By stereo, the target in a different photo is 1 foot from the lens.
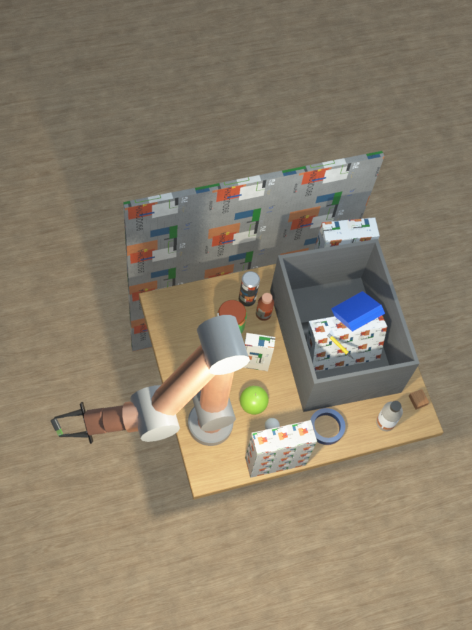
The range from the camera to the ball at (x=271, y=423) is 8.9 feet.
